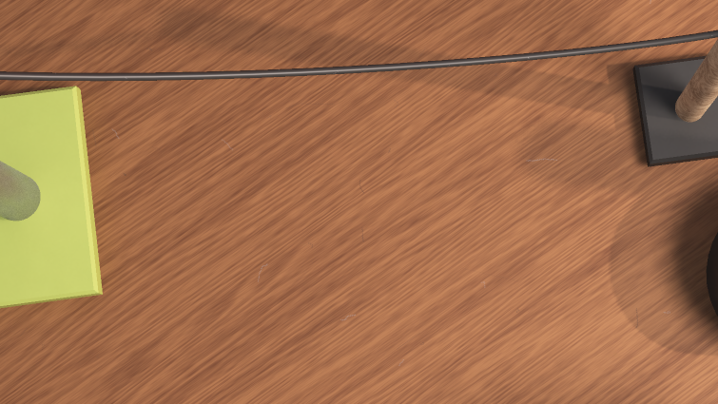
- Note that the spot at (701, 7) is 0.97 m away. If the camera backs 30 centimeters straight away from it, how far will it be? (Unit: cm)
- Going by the figure you gave, it's 127 centimeters.
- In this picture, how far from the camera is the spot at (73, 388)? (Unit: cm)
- Measured from the camera, the spot at (73, 388) is 96.4 centimeters away.
